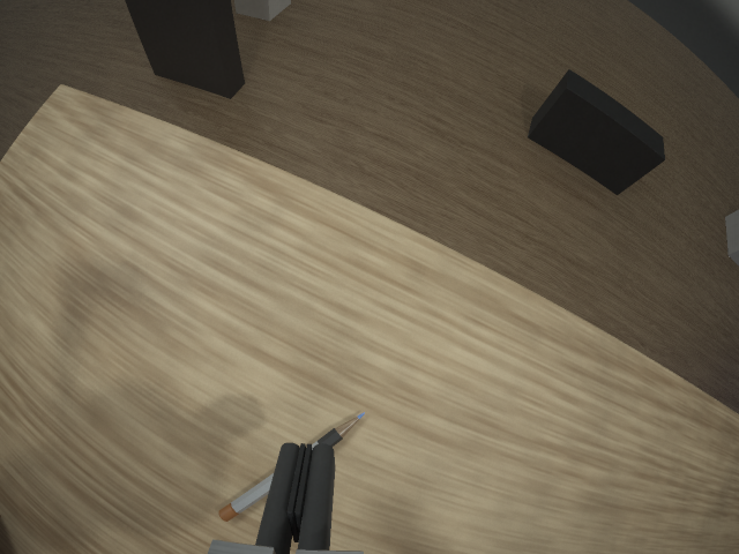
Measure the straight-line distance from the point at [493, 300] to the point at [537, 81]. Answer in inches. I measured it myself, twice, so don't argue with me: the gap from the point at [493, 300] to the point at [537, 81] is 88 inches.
88 inches.

